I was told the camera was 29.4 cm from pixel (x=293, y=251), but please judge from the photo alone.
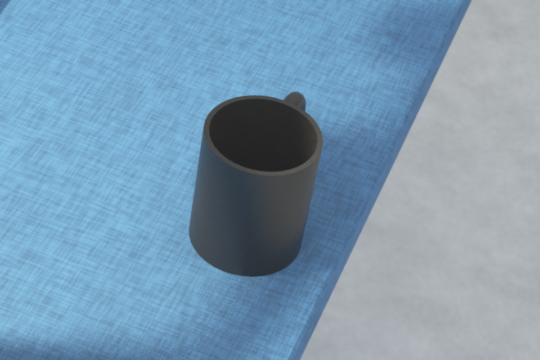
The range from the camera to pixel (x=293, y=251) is 89.8 cm.
